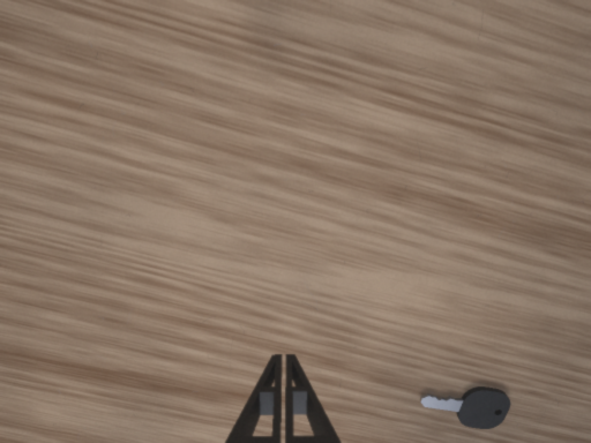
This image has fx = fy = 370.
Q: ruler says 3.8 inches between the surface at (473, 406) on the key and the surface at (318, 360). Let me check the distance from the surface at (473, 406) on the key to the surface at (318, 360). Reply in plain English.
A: 3.8 inches
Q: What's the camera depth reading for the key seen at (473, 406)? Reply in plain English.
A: The camera is 8.5 inches from the key seen at (473, 406).
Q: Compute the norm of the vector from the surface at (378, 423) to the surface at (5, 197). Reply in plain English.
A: I get 9.3 inches.
